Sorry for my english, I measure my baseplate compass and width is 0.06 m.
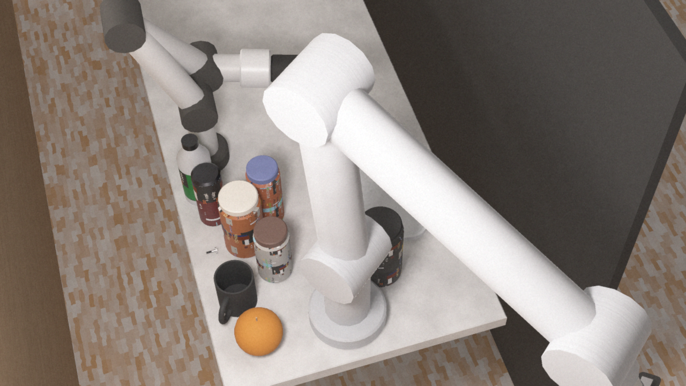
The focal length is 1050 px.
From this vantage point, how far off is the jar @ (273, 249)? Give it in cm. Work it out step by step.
Actual span ≈ 6.0 cm
Edge pixels: (255, 251), (290, 247)
Span in pixels = √((290 - 255)² + (251 - 247)²) = 35 px
Distance = focal length · actual span / span in pixels = 1050 · 6.0 / 35 = 180.0 cm
